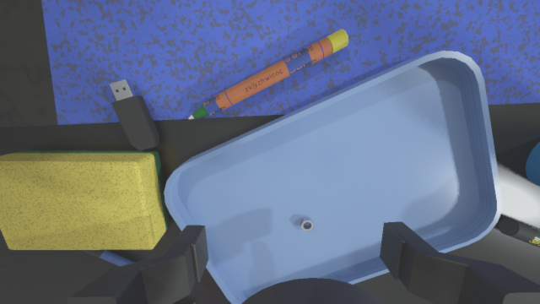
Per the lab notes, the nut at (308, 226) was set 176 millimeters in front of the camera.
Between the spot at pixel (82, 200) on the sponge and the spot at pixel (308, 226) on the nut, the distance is 166 millimeters.
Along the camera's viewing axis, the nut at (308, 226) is 176 millimeters out.
